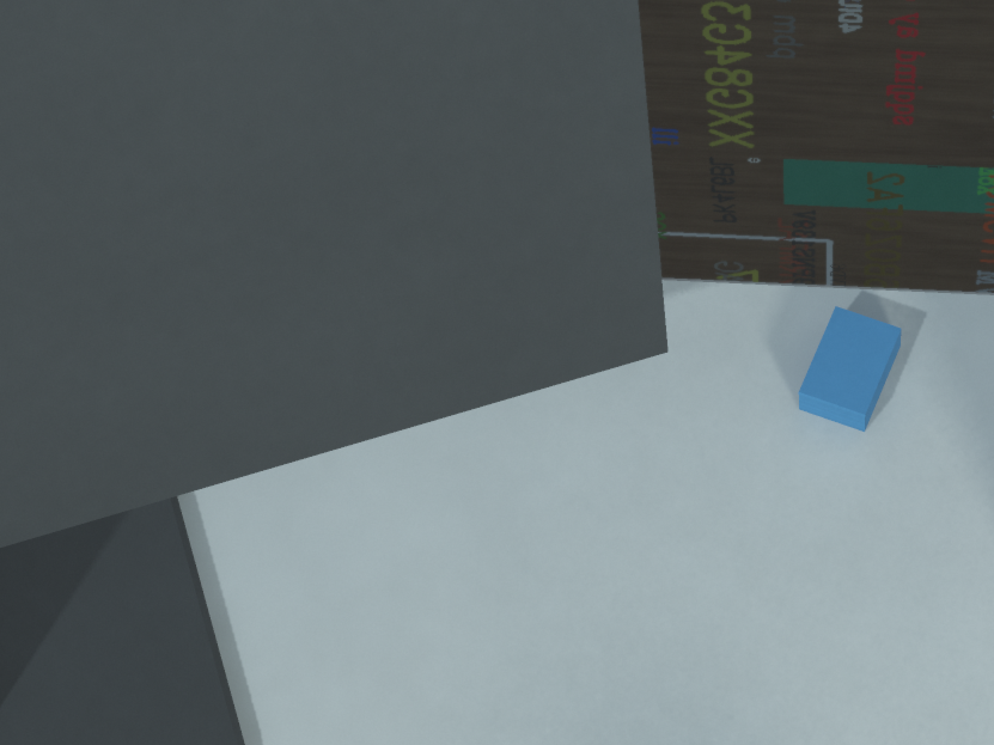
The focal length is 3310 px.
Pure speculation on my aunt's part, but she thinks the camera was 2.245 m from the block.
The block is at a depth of 1.139 m.
